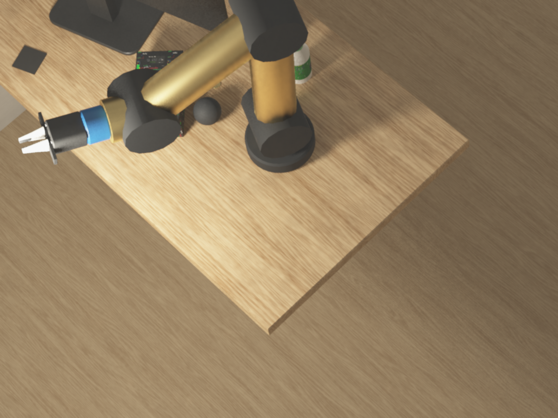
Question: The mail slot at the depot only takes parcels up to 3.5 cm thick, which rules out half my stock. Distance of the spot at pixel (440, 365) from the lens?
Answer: 343 cm.

